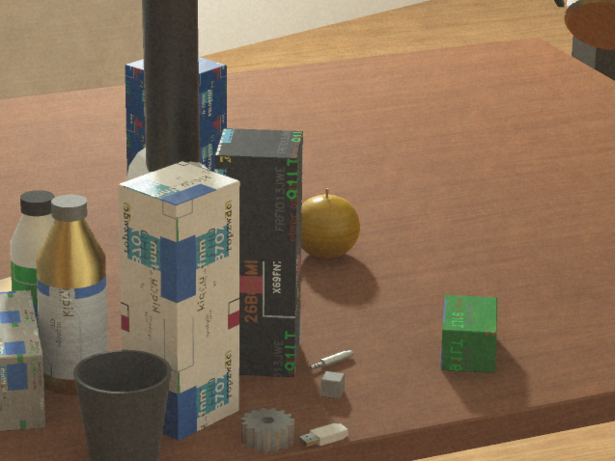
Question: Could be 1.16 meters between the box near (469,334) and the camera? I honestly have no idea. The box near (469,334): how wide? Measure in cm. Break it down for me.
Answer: Distance from the camera ~ 179.7 cm
Endpoints: (442, 332), (496, 335)
Size in the image = sqrt((496 - 442)**2 + (335 - 332)**2) = 54 px
Focal length ~ 2040 px
Physical size = distance from the camera * size in the image / focal length = 179.7 * 54 / 2040 = 4.8 cm
